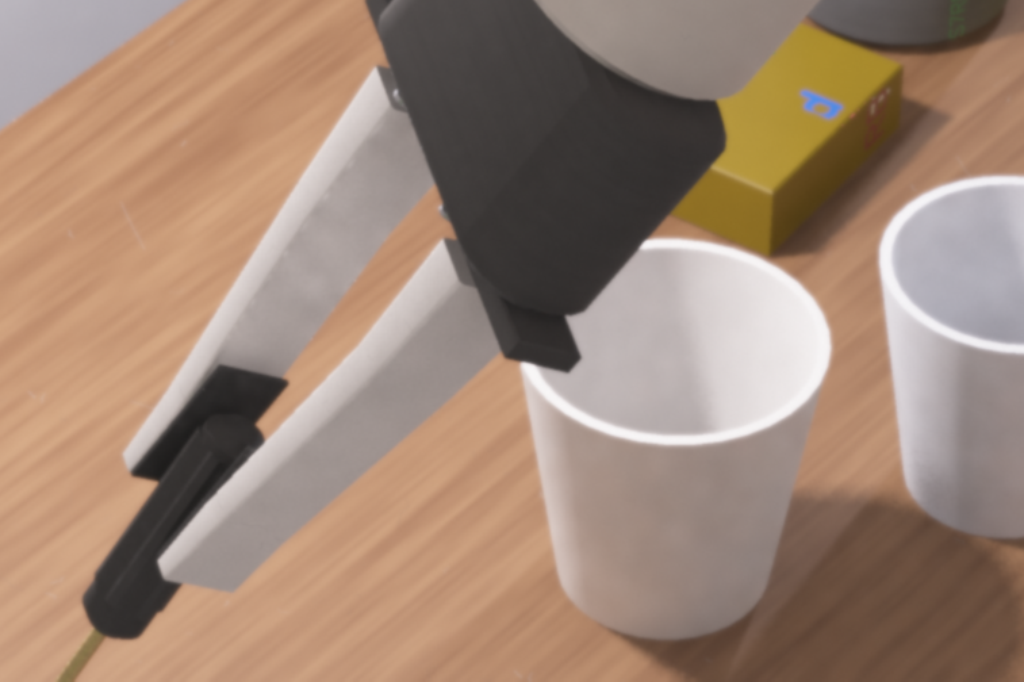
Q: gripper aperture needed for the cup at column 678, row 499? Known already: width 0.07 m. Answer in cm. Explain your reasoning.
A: Actual size = 7.0 cm, as given
There's nothing to calculate: the width is 7.0 cm.
